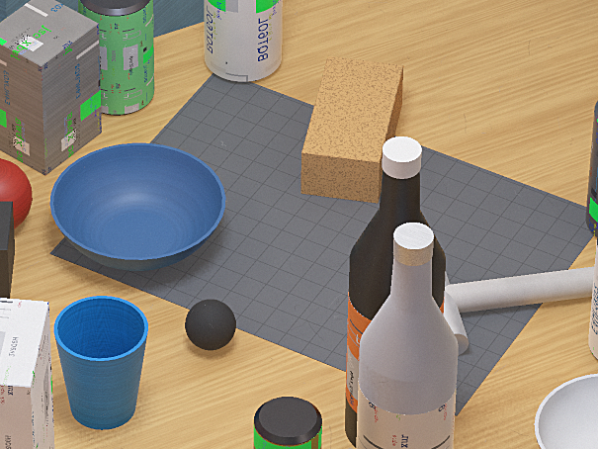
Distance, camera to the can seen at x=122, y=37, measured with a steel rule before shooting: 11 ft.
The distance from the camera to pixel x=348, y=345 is 10.1 ft.
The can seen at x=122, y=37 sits 11 ft from the camera.
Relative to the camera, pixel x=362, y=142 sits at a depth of 10.9 ft.
